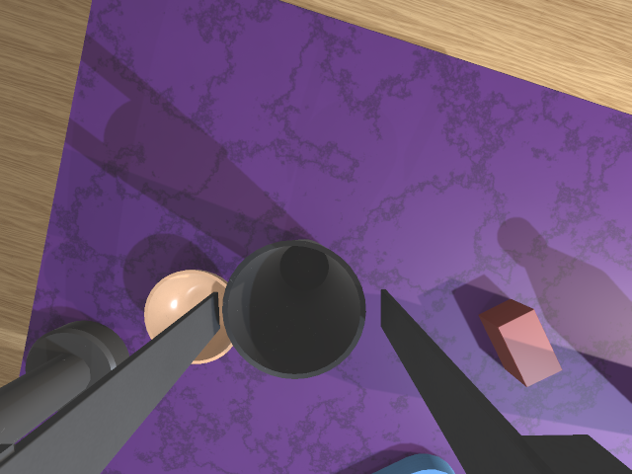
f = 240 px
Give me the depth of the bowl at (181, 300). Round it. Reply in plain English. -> The bowl at (181, 300) is at a depth of 24 cm.
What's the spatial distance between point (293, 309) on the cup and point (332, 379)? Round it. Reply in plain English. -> A straight line from point (293, 309) on the cup to point (332, 379) would be 11 cm long.
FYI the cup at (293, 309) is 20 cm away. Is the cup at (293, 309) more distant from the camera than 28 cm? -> no
